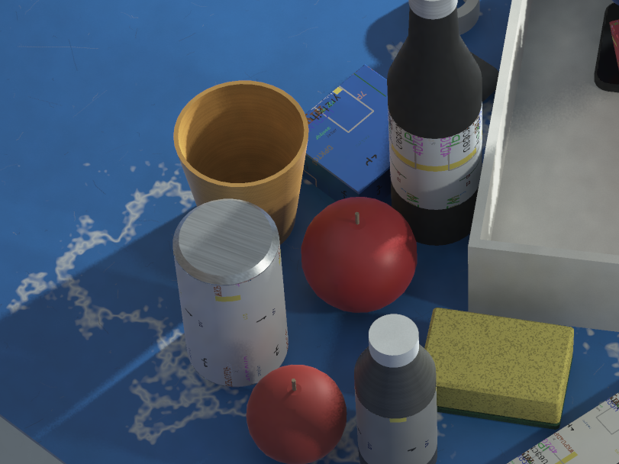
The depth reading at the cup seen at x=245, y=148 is 2.01 m.
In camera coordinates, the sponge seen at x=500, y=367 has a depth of 1.9 m.
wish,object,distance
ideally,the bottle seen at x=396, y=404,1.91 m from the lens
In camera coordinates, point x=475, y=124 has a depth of 1.92 m.
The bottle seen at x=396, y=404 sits 1.82 m from the camera.
